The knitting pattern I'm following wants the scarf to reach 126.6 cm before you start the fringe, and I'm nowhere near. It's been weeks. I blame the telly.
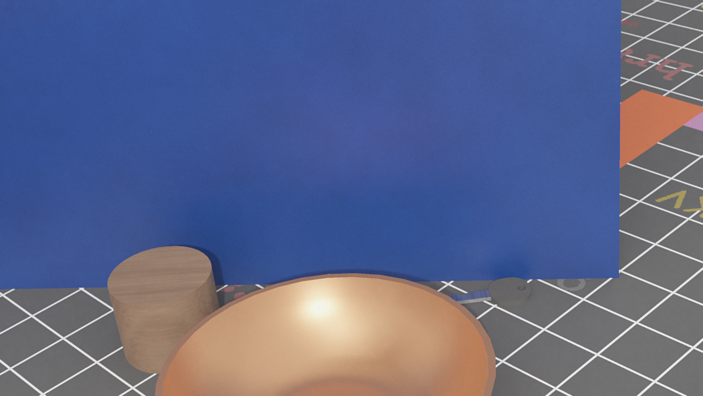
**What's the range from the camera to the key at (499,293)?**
That's 57.6 cm.

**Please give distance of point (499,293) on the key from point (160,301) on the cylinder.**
Approximately 16.1 cm.

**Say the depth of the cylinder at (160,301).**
It's about 53.6 cm away.

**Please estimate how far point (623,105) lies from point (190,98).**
29.9 cm

